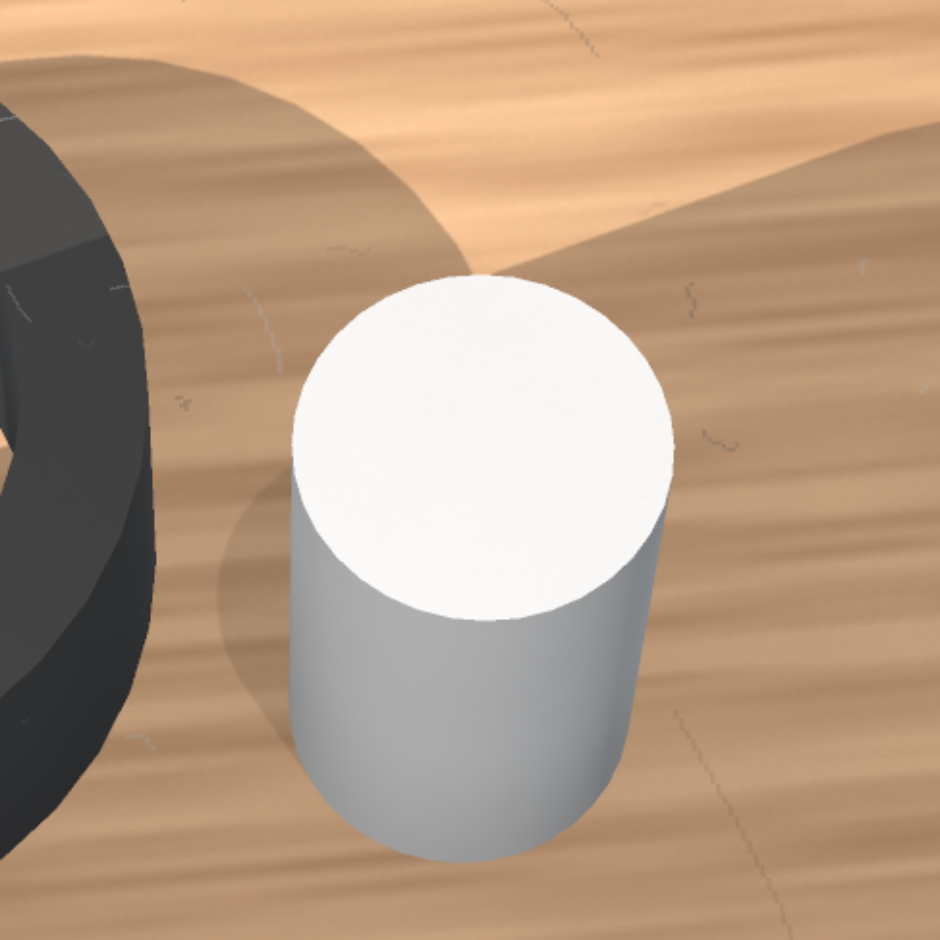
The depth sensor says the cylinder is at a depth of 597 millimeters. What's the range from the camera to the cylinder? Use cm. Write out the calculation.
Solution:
Depth = 59.7 cm (from the question)
There's nothing to calculate: the depth is 59.7 cm.
